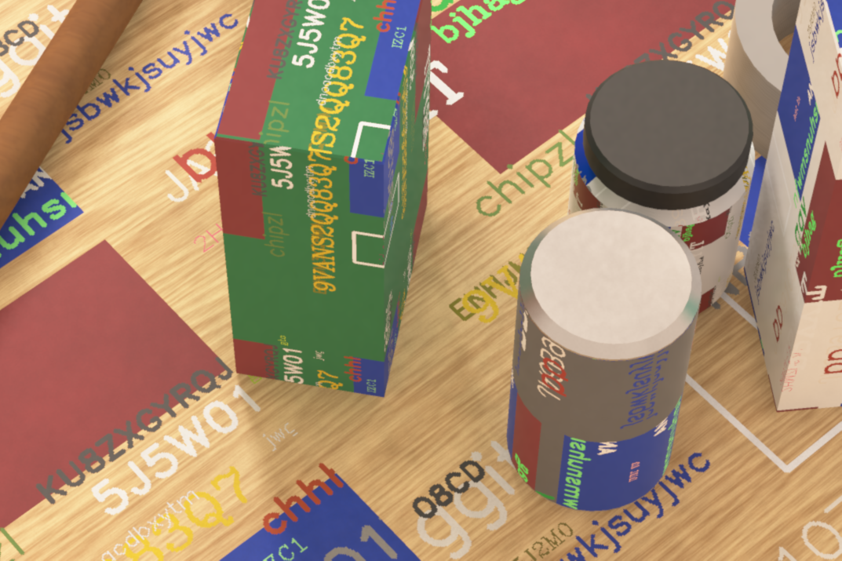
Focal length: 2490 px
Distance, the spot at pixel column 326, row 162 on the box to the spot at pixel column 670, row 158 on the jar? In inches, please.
Measured in 3D, the distance from the spot at pixel column 326, row 162 on the box to the spot at pixel column 670, row 158 on the jar is 5.9 in.
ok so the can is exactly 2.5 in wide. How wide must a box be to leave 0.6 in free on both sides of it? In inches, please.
Going by the figure you gave, it's 3.7 in.
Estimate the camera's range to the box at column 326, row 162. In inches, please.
The z-distance from the camera to the box at column 326, row 162 is 34.4 in.
